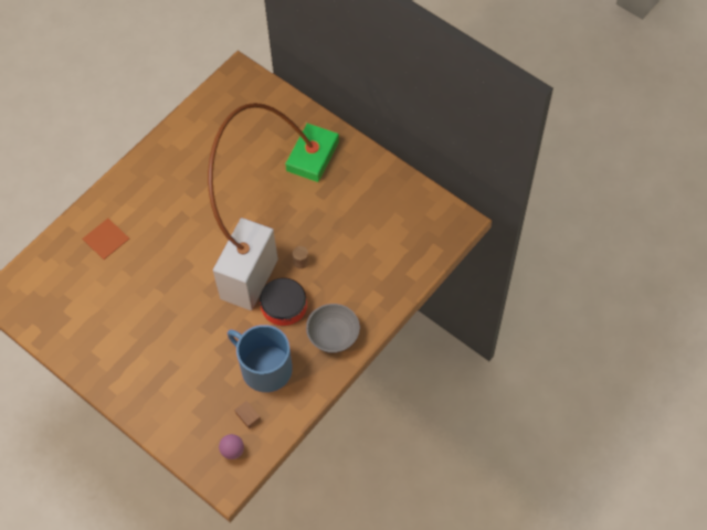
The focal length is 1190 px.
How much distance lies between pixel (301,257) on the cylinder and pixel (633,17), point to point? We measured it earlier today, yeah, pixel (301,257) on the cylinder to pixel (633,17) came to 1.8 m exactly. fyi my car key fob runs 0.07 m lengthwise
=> 1.8 m
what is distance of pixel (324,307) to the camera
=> 2.14 m
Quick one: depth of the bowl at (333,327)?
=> 2.15 m
